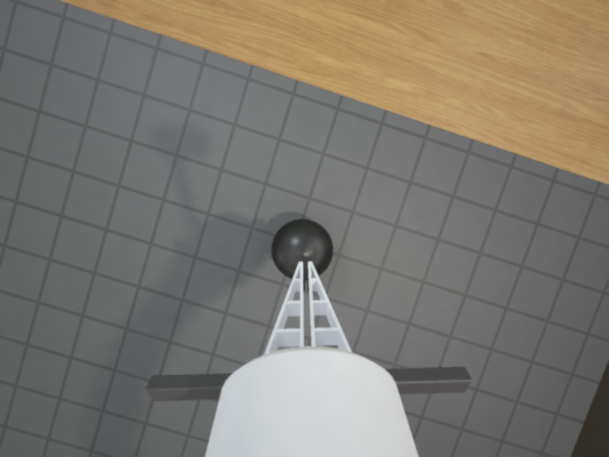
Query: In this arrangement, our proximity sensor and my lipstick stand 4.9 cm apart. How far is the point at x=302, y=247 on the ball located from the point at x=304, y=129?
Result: 14.8 cm
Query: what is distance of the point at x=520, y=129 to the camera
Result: 110.3 cm
